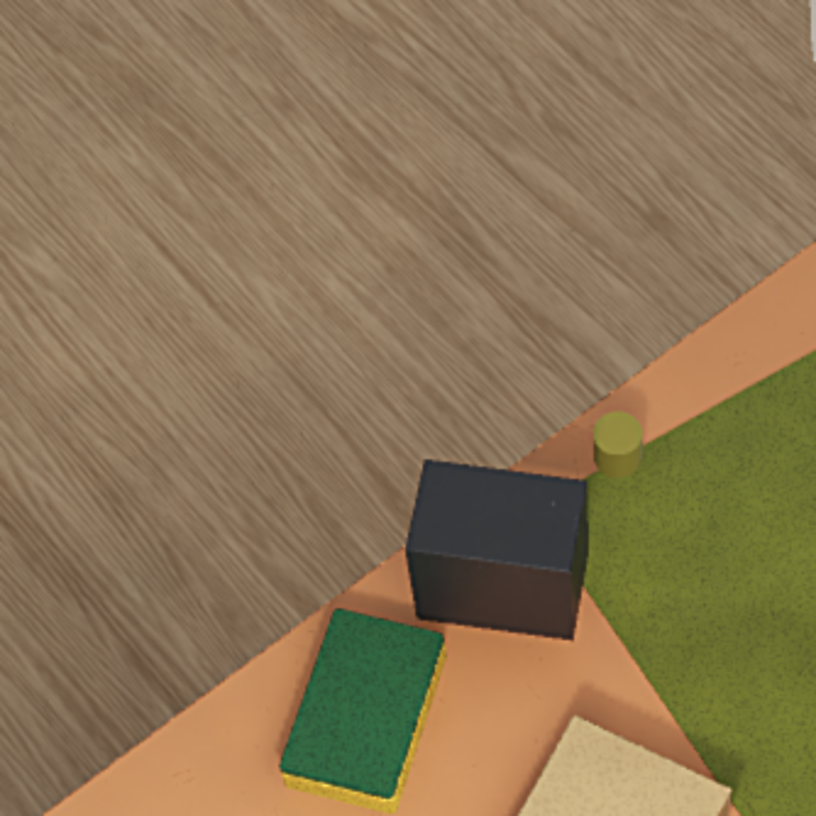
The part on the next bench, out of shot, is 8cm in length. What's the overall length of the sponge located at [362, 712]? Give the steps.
Depth ≈ 135.2 cm
Edge pixels: (334, 797), (392, 620)
Apparent size = √((392 − 334)² + (797 − 620)²) = 186 px
Focal length ≈ 2480 px
True size = depth × apparent size / focal length = 135.2 × 186 / 2480 = 10.1 cm
